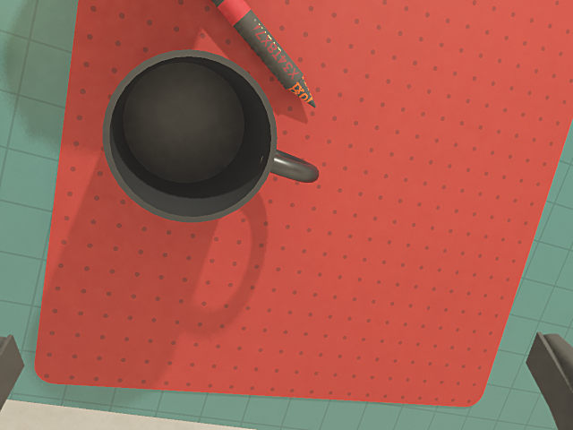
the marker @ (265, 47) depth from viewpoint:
310 millimeters
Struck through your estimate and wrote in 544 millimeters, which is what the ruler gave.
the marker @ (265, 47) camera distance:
544 millimeters
